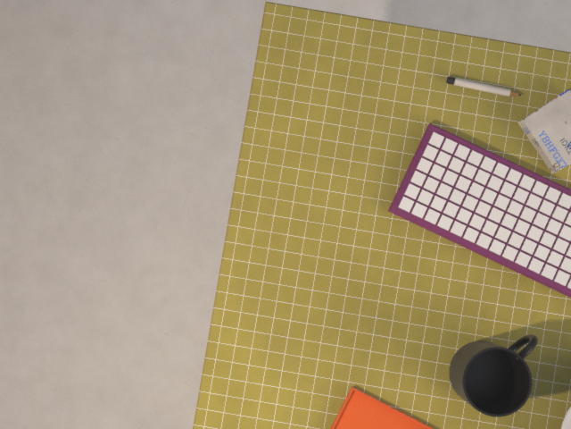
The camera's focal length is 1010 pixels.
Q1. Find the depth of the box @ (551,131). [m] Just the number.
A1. 1.33

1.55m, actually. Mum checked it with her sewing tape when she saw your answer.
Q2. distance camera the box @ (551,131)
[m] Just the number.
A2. 1.55

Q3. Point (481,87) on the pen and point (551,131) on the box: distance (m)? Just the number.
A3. 0.13

